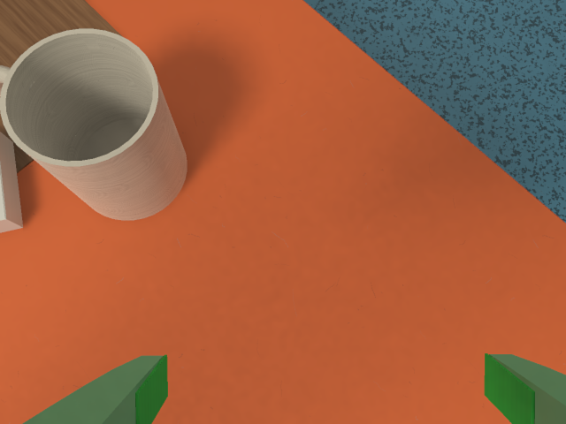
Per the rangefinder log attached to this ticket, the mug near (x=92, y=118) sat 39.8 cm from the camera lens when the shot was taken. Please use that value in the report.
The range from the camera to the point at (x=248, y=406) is 36.6 cm.
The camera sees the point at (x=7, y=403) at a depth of 35.8 cm.
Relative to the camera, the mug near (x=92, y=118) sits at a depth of 39.8 cm.
